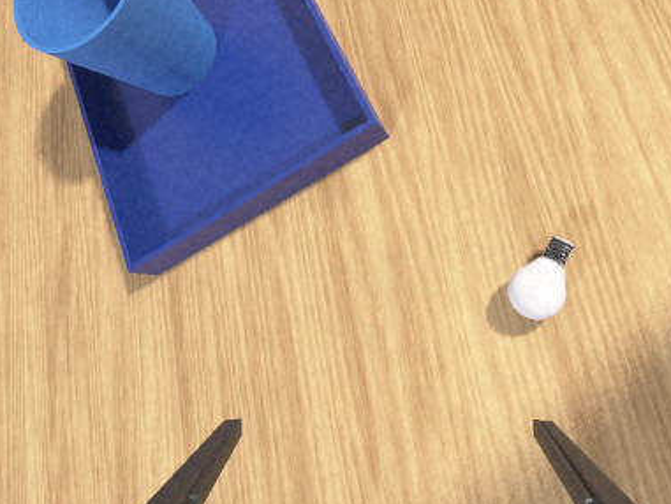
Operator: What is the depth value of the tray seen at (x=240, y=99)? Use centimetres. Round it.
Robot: 32
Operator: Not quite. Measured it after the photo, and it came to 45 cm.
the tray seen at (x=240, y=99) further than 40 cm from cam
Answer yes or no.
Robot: yes
